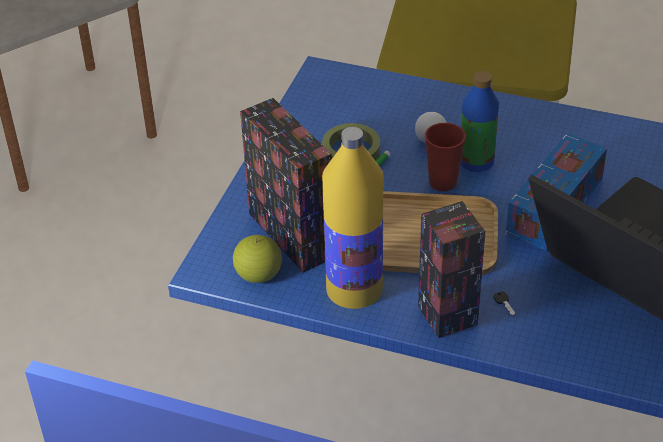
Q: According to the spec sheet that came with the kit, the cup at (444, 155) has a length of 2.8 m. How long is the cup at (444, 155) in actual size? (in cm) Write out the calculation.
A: 2.8 m can't be right, so I'll go by the picture.
Distance: about 216.1 cm
Edges: (445, 122), (445, 191)
Span in the image = 191 - 122 = 69 px
Focal length: about 1290 px
Real span = distance * span in the image / focal length = 216.1 * 69 / 1290 = 11.6 cm
